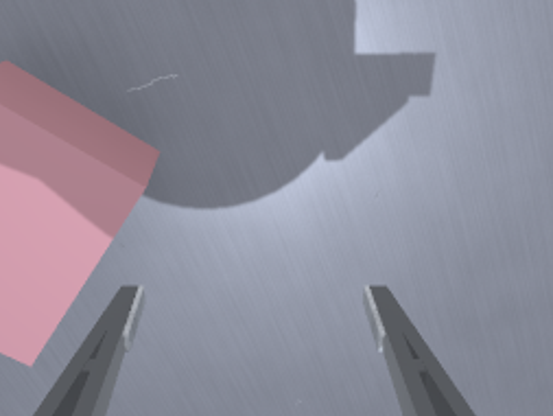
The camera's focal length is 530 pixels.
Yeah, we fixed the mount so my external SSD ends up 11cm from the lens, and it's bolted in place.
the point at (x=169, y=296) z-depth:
19.7cm
